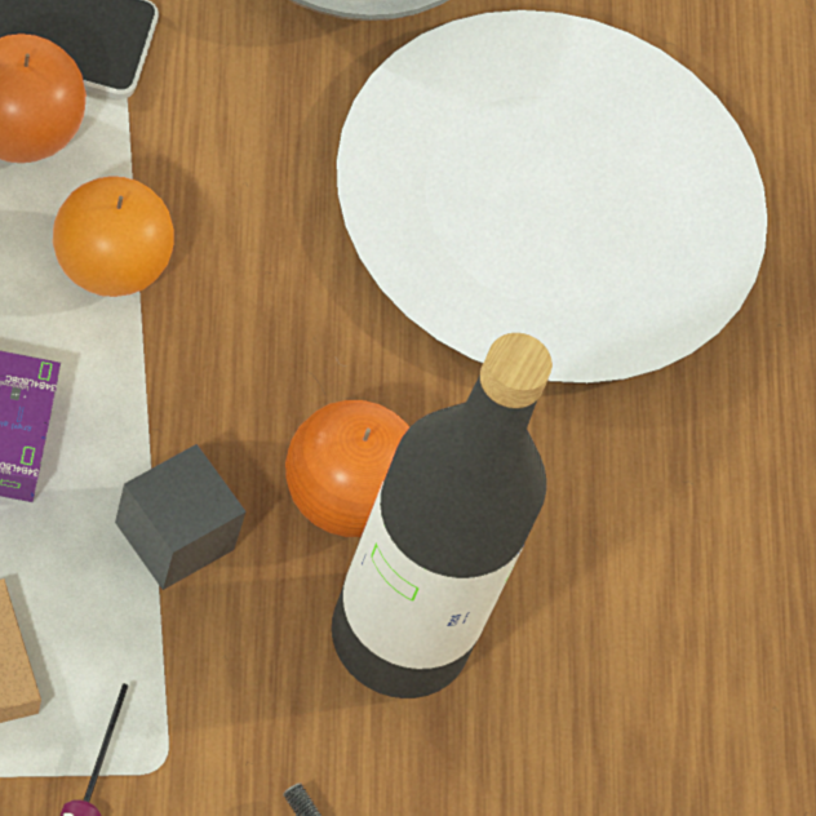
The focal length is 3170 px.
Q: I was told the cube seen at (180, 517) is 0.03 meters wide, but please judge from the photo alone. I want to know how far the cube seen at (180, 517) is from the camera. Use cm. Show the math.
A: Actual size ≈ 6.0 cm
Endpoints: (134, 548), (225, 484)
Size in the image = √((225 - 134)² + (548 - 484)²) = 111 px
Distance from the camera = focal length · actual size / size in the image = 3170 · 6.0 / 111 = 171.4 cm
